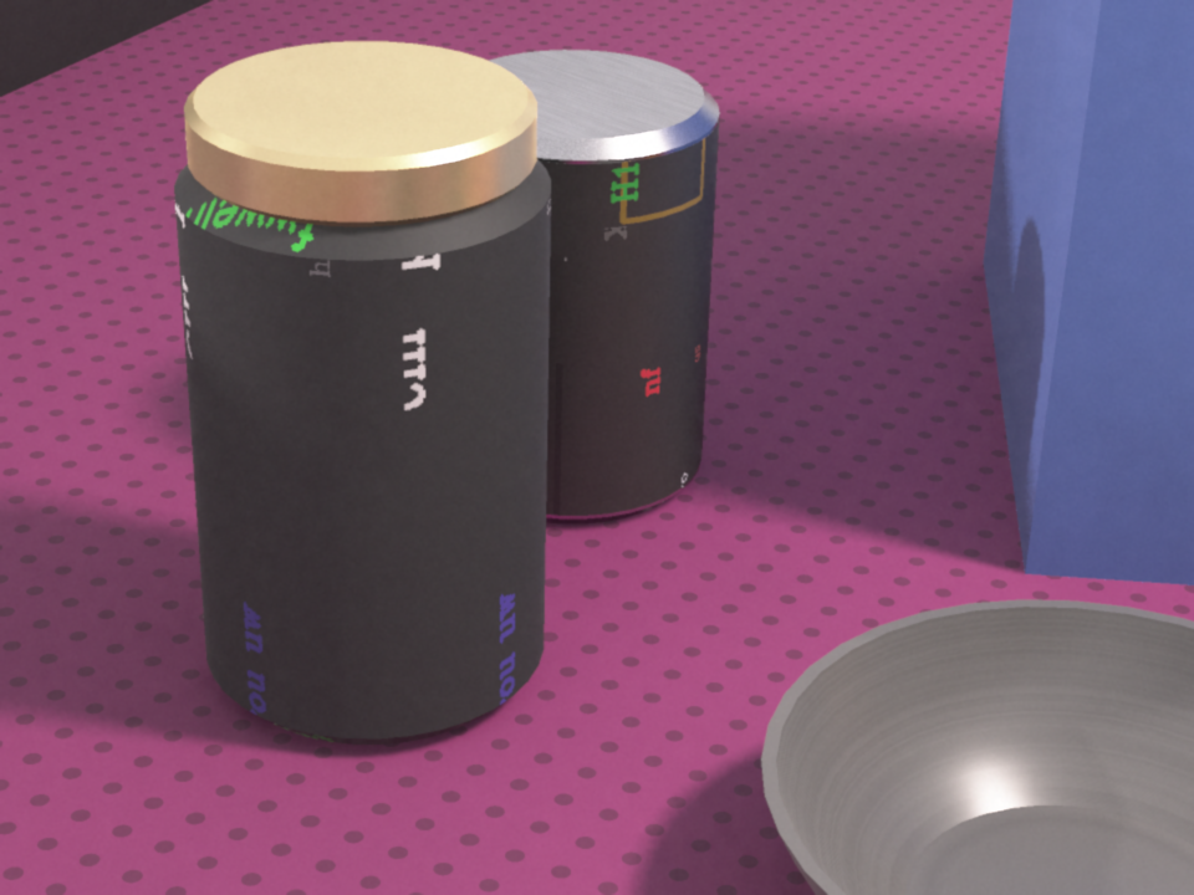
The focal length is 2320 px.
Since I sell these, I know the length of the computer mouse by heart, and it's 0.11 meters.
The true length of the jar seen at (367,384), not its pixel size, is 0.158 meters.
